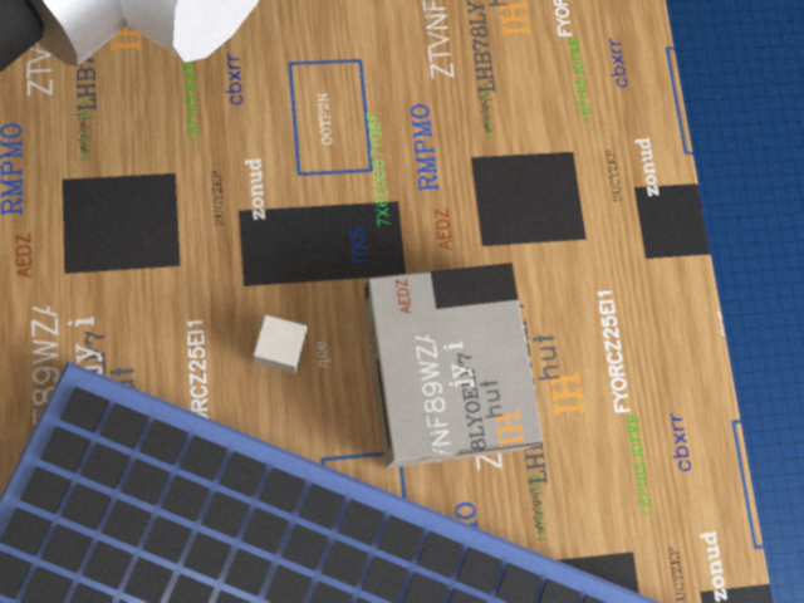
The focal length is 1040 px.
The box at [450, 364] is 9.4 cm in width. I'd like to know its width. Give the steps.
Real span = 9.4 cm (given)
No estimate is needed, so the answer is 9.4 cm.
